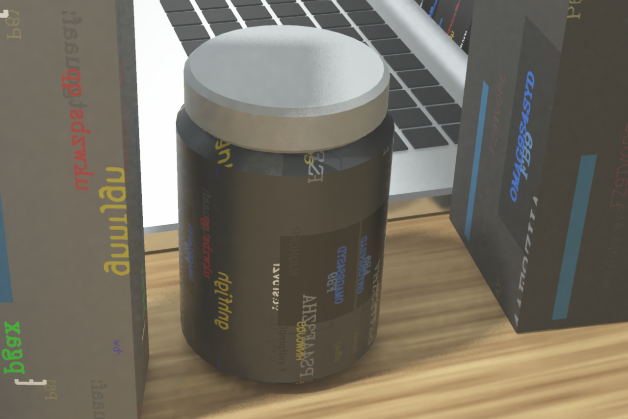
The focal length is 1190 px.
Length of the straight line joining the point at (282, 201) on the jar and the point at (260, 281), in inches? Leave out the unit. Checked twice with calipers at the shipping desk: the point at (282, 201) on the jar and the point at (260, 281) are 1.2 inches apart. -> 1.2
